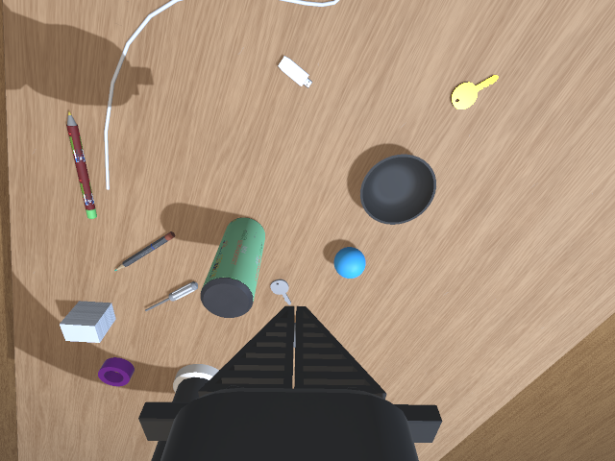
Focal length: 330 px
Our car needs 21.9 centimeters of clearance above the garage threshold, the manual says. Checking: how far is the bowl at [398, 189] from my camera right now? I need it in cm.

40.9

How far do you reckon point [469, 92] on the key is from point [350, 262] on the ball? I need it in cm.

23.5

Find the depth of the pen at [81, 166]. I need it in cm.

38.2

